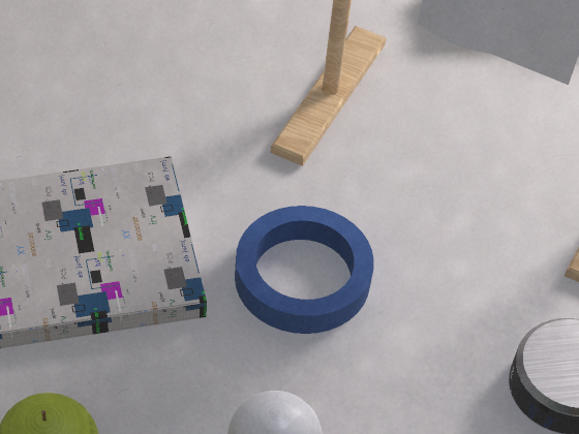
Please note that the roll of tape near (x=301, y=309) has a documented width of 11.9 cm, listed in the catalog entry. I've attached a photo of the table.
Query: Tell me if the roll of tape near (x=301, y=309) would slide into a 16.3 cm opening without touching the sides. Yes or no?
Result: Yes
